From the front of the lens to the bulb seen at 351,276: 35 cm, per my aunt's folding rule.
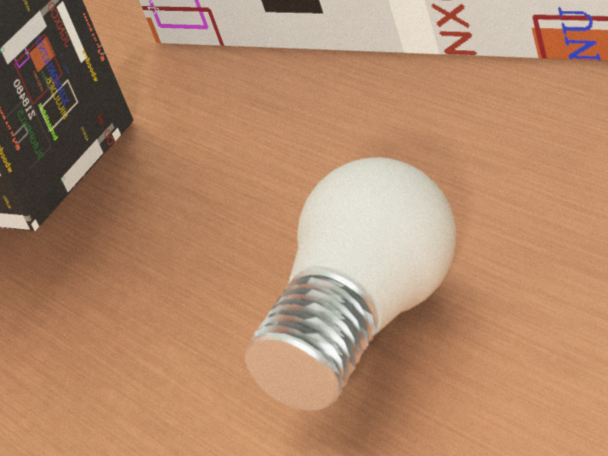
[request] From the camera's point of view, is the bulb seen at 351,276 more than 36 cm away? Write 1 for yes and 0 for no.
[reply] 0
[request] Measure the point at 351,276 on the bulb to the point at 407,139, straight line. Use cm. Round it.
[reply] 10 cm
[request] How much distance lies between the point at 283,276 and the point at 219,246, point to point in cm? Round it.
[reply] 3 cm
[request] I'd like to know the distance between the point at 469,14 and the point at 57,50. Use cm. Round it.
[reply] I get 13 cm.
